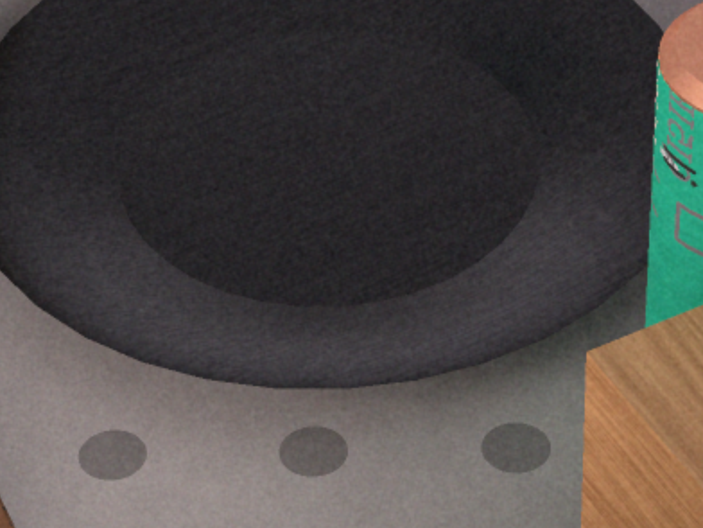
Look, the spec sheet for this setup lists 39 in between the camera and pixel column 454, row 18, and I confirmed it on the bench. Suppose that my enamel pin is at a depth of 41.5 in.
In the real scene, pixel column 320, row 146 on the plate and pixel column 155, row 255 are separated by 2.8 in, point to point.
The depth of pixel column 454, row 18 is 39 in.
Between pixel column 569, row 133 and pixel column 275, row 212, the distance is 3.8 in.
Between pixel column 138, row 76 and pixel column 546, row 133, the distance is 5.2 in.
